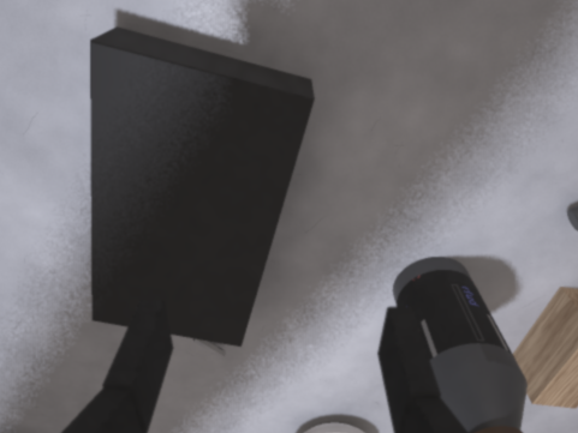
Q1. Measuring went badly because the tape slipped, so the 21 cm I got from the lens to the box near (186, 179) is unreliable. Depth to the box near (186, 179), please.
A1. 23 cm.

